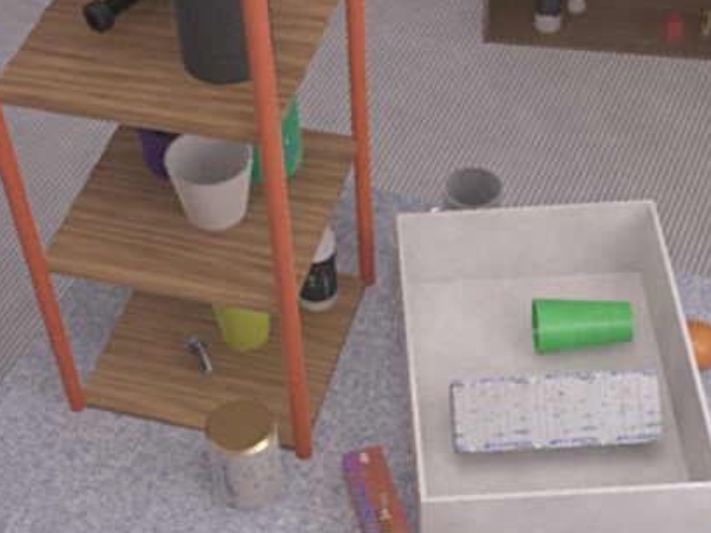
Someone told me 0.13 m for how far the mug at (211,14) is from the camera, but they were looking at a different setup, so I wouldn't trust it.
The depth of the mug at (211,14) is 1.26 m.
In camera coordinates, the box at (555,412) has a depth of 1.53 m.
